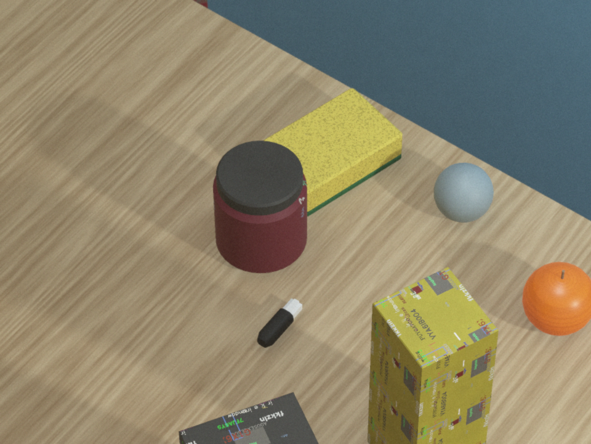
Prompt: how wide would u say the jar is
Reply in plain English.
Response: About 0.08 meters.

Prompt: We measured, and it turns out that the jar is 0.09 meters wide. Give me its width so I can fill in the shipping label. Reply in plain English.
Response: 0.09 meters

